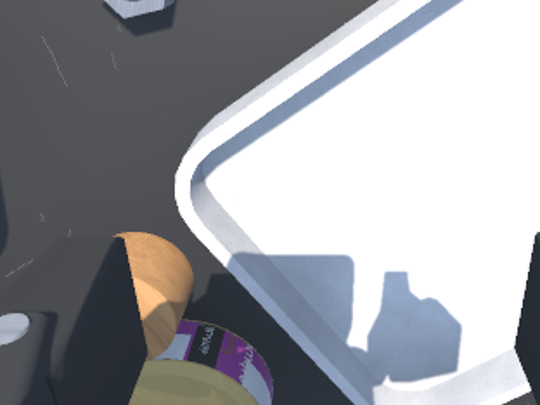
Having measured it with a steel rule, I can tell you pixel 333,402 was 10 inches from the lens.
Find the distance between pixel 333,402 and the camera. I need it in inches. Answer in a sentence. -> Pixel 333,402 sits 10 inches from the camera.
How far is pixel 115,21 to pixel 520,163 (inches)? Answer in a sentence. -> The straight-line distance between pixel 115,21 and pixel 520,163 is 5.6 inches.
